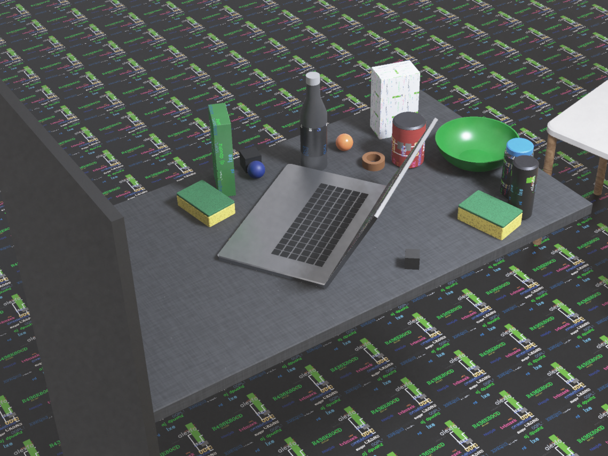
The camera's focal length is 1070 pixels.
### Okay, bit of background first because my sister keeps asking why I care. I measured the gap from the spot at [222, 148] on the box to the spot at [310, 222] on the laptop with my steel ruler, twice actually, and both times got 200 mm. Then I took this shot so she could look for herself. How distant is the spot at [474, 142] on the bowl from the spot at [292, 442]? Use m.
~0.82 m.

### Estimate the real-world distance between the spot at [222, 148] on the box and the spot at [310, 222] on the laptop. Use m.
0.2 m.

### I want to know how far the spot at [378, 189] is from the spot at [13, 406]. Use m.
~1.11 m.

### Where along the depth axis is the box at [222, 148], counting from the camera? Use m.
~1.84 m.

